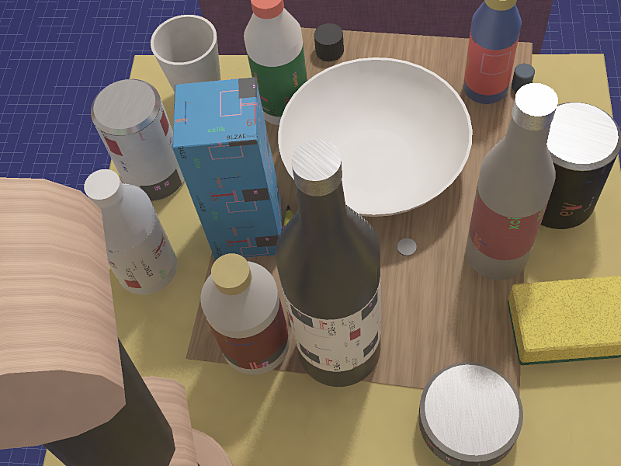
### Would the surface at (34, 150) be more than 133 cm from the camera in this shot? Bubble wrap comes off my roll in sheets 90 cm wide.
yes

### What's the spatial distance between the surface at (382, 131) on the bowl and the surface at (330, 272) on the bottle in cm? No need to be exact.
34 cm

